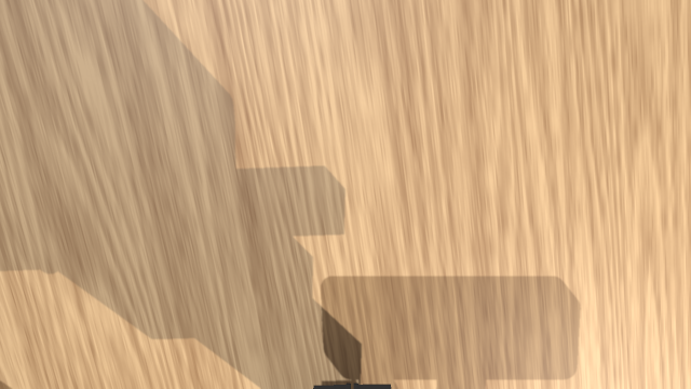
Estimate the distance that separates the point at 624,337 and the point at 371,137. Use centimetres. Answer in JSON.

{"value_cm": 10.1}

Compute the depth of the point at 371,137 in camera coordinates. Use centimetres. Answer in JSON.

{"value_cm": 12.4}

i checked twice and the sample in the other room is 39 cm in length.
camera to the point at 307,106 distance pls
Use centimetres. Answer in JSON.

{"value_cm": 12.2}

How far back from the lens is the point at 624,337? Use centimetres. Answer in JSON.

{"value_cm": 13.6}

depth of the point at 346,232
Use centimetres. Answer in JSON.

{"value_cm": 12.9}

